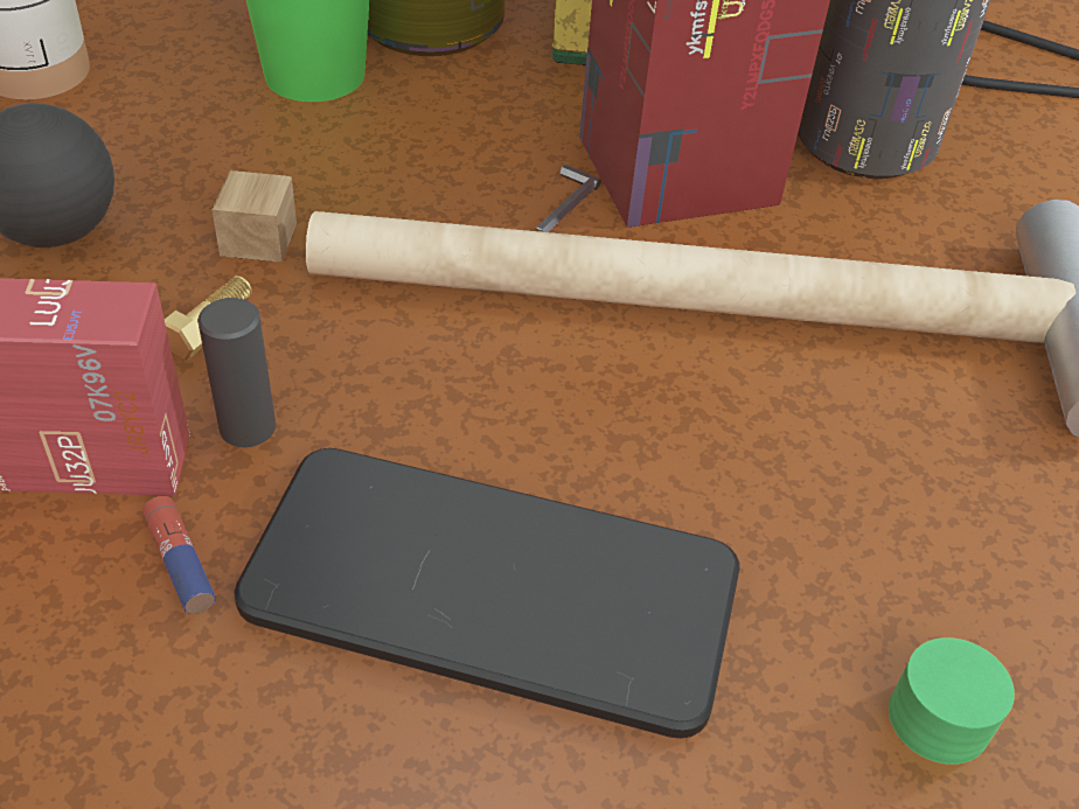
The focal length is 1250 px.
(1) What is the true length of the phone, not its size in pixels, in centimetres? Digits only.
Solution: 15.1
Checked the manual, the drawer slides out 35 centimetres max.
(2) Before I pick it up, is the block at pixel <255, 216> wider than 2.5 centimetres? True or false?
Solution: true
